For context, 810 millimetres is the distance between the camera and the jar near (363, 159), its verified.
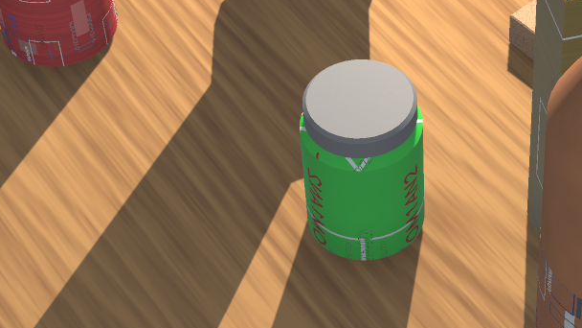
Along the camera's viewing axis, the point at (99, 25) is 945 millimetres out.
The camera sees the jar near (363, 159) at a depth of 810 millimetres.
